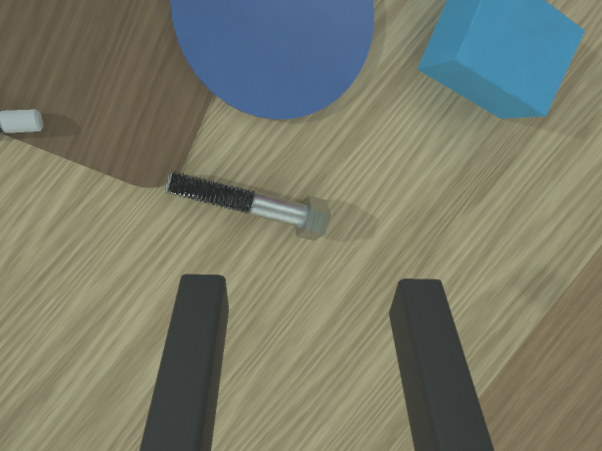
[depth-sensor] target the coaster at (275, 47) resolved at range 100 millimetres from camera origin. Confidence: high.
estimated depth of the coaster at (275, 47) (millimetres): 100
